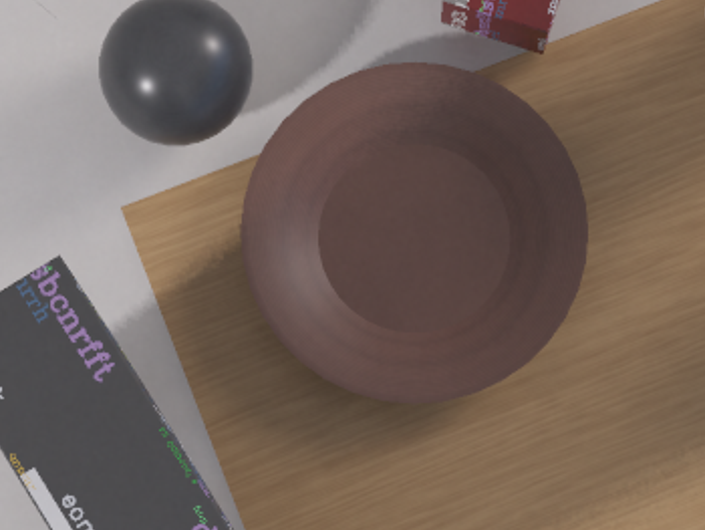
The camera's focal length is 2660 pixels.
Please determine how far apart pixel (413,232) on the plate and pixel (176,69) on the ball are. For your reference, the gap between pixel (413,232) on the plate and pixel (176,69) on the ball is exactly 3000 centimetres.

Roughly 13.1 centimetres. The 3000 centimetres figure must have the wrong number or unit.

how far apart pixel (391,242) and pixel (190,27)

About 13.2 centimetres

